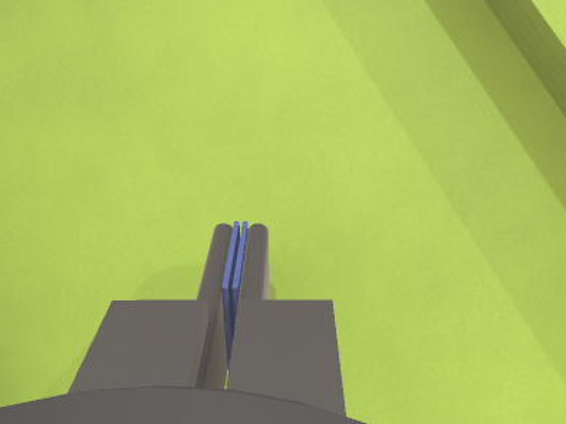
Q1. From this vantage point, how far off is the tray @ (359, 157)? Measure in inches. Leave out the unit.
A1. 4.5

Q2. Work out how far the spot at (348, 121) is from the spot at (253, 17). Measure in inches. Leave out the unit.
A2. 1.4

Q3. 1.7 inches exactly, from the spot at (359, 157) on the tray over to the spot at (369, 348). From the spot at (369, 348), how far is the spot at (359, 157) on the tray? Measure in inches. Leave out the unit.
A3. 1.7

